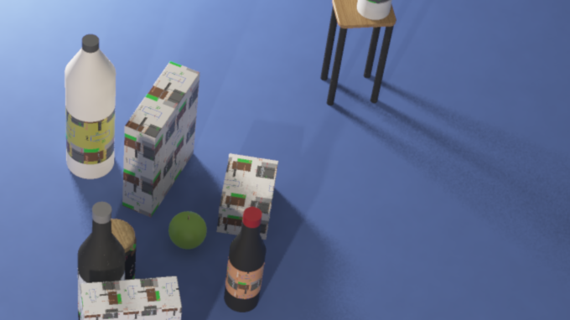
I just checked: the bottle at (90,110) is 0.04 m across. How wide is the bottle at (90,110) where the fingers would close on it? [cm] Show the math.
Physical size ≈ 4.0 cm, as given
There's nothing to calculate: the width is 4.0 cm.
